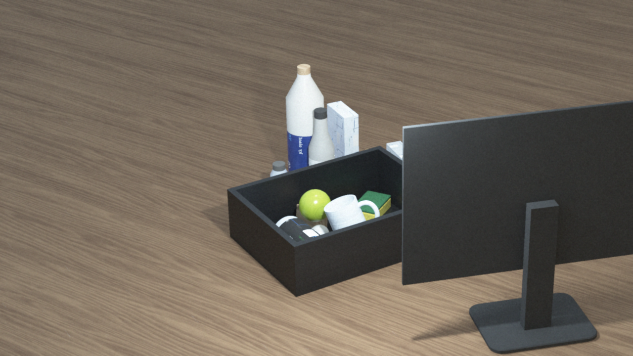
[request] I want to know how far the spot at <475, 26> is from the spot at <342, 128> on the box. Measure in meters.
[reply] 1.1 m or so.
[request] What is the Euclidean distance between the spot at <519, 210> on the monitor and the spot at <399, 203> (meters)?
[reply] About 0.59 m apart.
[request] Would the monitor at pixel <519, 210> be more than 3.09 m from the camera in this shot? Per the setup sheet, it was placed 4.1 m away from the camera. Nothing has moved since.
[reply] yes
